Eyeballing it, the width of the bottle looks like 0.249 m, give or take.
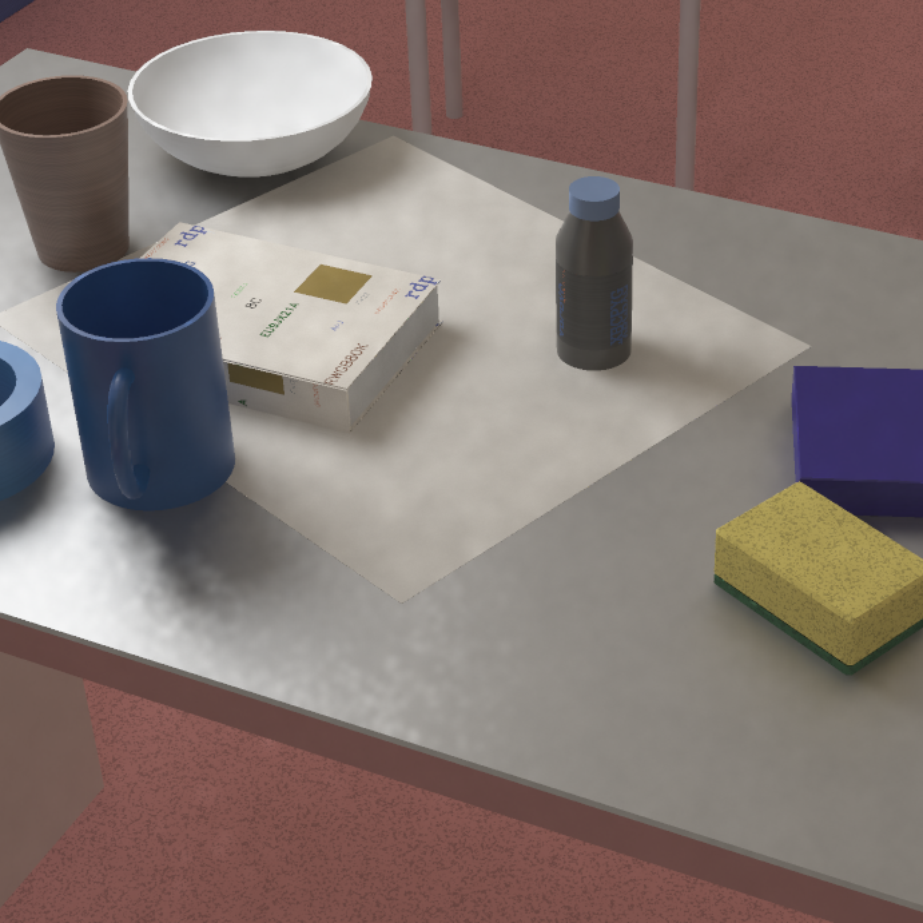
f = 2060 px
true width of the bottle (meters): 0.045
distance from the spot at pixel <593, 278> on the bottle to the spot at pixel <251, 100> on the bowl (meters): 0.421
